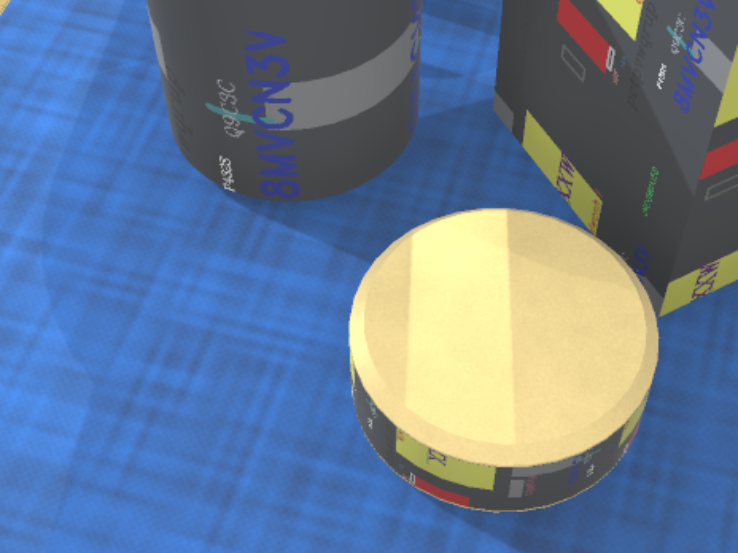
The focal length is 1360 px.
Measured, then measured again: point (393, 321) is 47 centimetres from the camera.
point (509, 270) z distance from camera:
48.2 centimetres
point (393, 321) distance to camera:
47 centimetres
